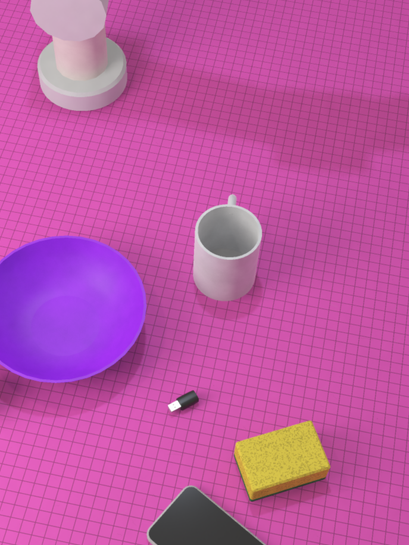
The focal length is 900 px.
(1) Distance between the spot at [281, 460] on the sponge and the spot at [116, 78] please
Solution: ~22.3 inches.
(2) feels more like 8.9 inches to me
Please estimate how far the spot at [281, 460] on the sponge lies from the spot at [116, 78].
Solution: ~22.3 inches.
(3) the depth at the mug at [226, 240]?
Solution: ~43.1 inches.
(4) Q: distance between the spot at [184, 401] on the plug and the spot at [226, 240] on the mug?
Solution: ~8.4 inches.
